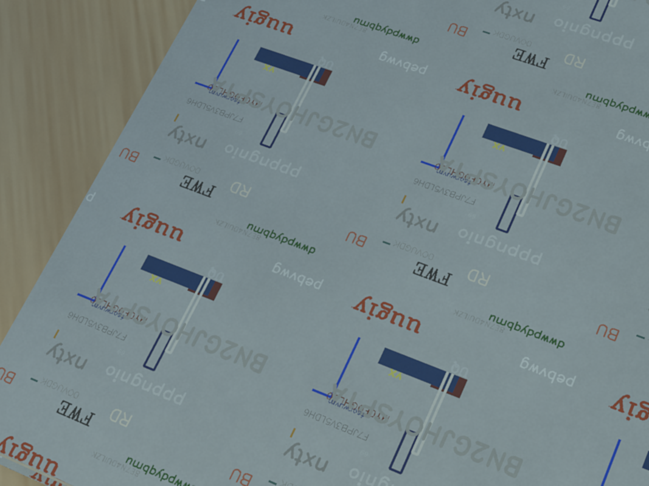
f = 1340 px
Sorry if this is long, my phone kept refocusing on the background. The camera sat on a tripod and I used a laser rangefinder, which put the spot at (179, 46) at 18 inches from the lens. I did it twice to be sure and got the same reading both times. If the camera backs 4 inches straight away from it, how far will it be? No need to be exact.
22 inches
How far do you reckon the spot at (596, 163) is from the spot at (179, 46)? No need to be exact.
6 inches
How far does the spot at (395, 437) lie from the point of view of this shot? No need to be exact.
15 inches
